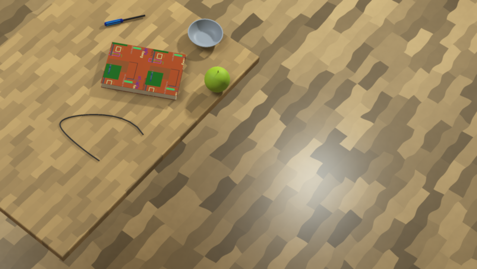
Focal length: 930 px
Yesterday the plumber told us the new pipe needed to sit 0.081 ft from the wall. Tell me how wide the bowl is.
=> roughly 0.4 ft
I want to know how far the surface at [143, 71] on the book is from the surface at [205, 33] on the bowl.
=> roughly 0.8 ft
